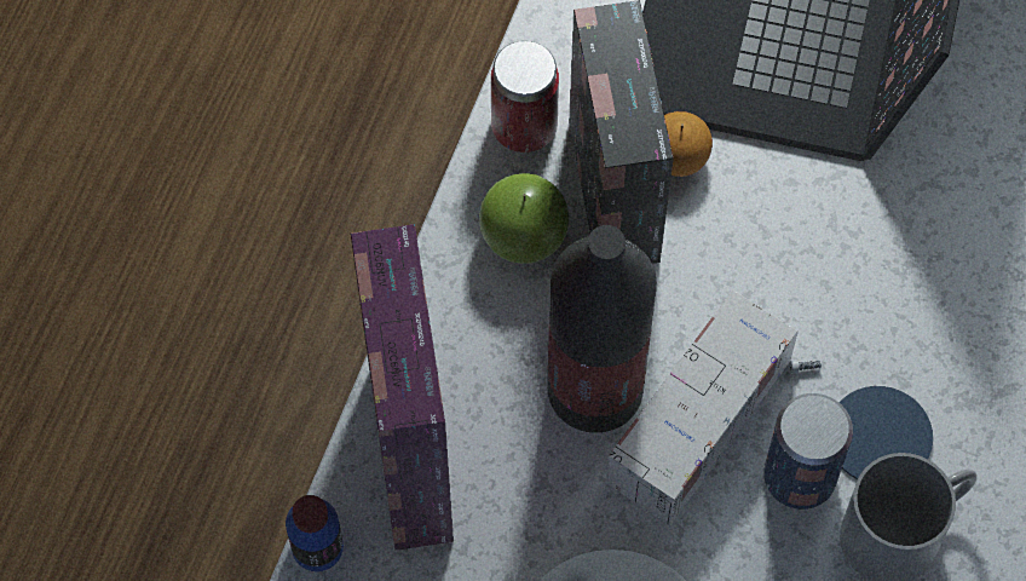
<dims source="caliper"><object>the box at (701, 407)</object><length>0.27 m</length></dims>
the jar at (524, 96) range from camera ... 2.98 m
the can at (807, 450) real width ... 0.08 m
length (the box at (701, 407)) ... 0.27 m
